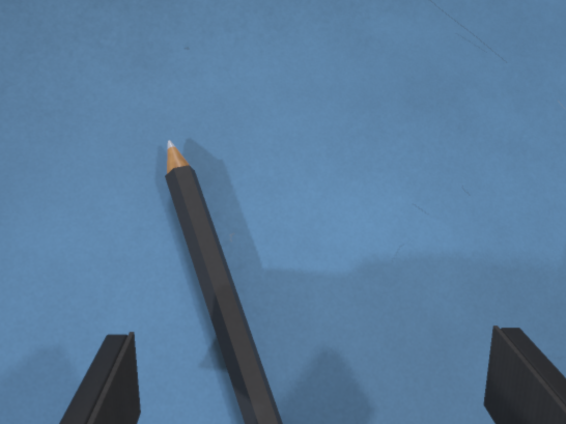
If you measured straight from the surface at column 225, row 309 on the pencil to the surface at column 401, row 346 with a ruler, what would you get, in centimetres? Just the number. 5
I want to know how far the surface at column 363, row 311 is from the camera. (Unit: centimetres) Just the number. 14.7
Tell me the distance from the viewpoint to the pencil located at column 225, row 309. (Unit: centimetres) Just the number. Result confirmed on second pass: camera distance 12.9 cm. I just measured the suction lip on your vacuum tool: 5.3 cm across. 12.9
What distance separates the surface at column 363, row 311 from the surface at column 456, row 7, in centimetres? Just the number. 13.8
